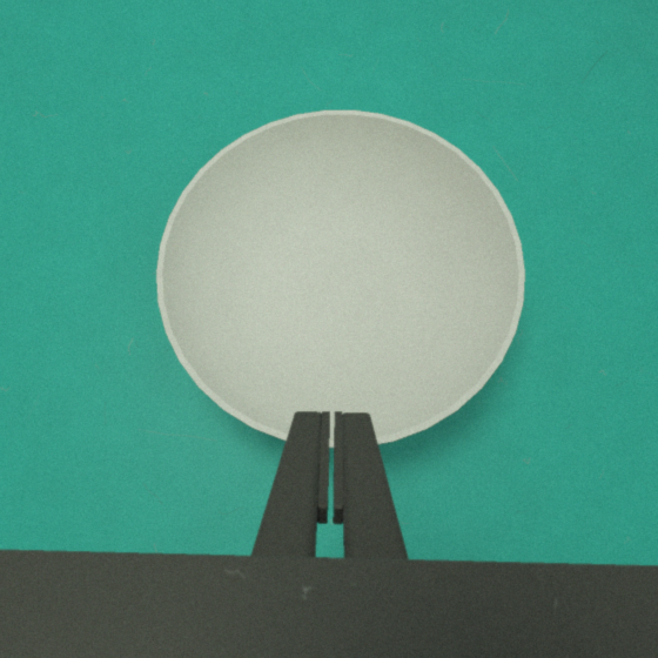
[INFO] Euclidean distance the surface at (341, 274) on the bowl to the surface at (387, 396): 9 cm
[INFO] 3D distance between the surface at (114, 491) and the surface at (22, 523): 5 cm
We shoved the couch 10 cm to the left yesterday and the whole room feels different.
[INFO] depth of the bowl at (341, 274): 29 cm
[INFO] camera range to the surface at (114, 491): 26 cm
